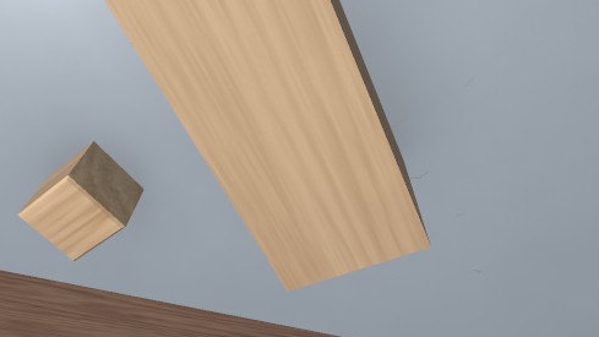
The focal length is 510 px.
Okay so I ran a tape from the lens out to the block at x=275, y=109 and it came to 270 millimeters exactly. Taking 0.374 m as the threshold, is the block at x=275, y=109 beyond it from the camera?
No.
